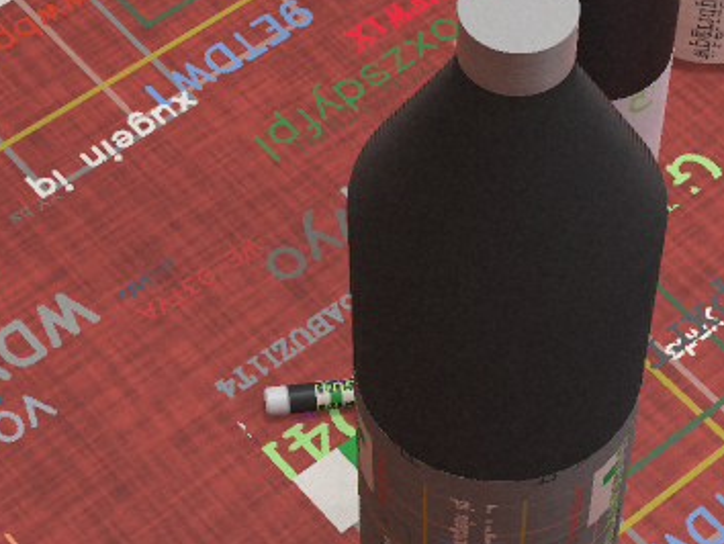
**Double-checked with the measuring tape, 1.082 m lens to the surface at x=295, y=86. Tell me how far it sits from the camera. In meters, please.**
1.082 m

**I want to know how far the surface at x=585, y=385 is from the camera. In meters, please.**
roughly 0.709 m

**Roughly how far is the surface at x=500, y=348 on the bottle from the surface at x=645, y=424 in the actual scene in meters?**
roughly 0.302 m

